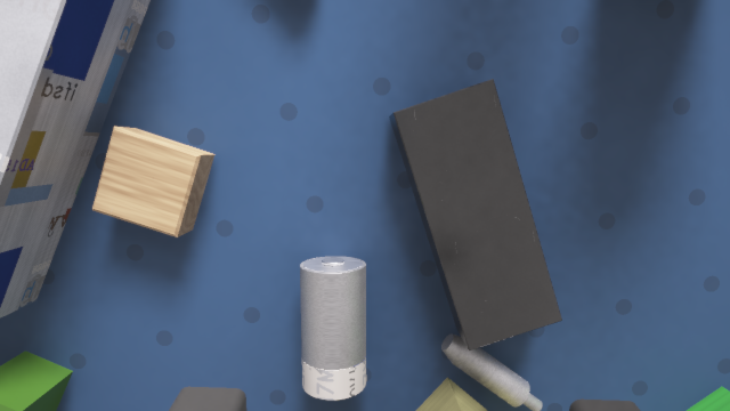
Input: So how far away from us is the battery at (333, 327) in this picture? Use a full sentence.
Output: The camera sees the battery at (333, 327) at a depth of 6.5 inches.
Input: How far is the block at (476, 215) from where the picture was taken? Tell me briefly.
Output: The scene depth at the block at (476, 215) is 6.4 inches.
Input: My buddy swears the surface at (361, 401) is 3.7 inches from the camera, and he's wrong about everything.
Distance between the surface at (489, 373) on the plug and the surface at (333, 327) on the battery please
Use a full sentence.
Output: The direct distance between the surface at (489, 373) on the plug and the surface at (333, 327) on the battery works out to 2.8 inches.
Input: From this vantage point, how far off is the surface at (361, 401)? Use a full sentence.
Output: The camera sees the surface at (361, 401) at a depth of 7.7 inches.
